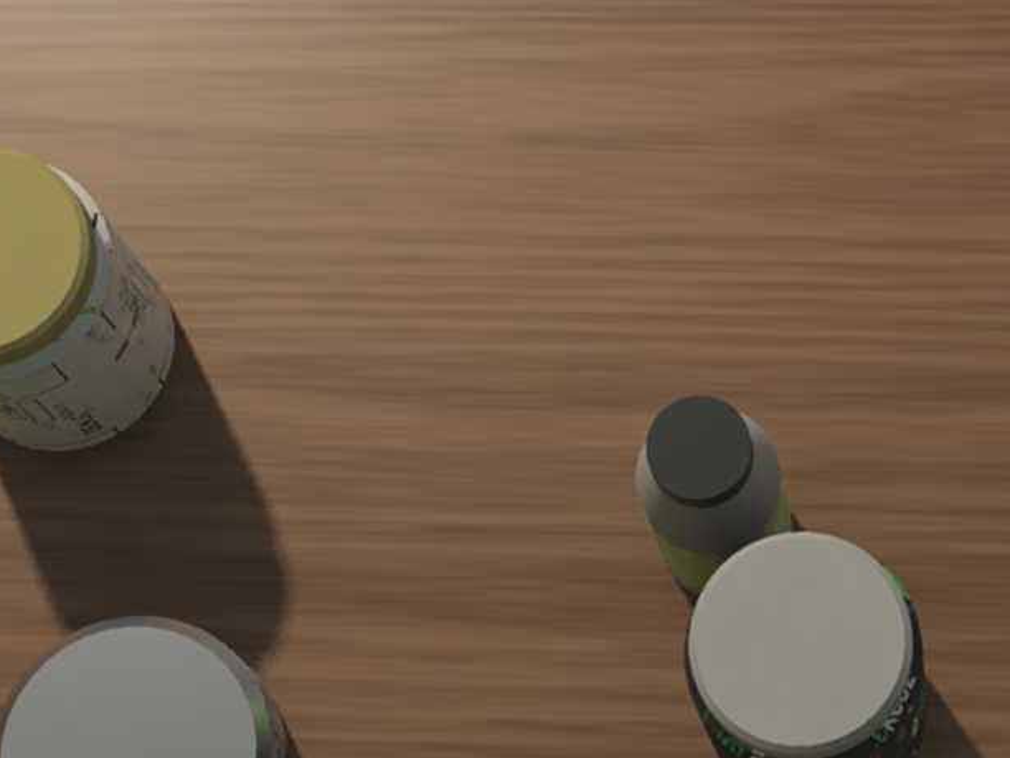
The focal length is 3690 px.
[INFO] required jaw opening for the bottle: 43 mm
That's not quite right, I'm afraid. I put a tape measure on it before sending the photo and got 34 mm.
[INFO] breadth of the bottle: 34 mm
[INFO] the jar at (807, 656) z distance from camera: 816 mm
